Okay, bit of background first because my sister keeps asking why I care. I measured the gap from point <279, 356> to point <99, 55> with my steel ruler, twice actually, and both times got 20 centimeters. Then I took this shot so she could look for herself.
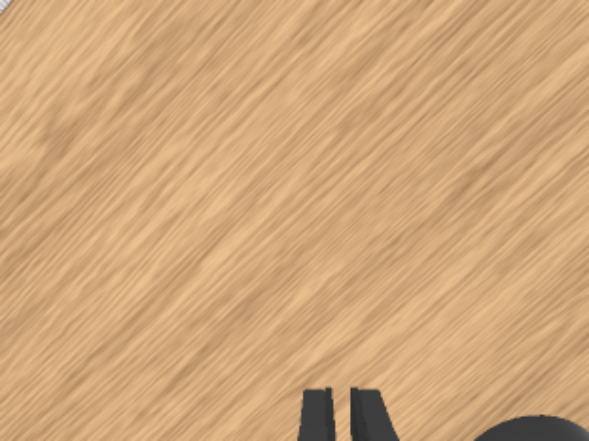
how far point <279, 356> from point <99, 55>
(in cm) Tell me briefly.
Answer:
Based on your figure, 20 cm.
